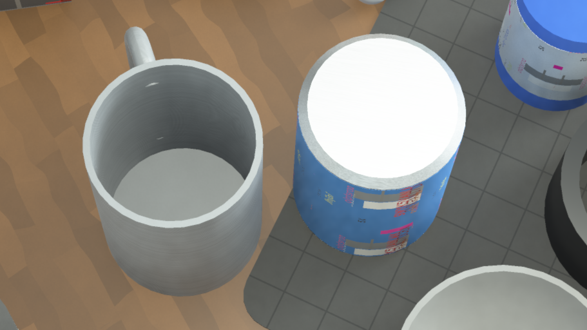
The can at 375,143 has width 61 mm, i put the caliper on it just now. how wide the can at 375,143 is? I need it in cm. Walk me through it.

Physical size ≈ 6.1 cm (from the question)
No estimate is needed, so the answer is 6.1 cm.
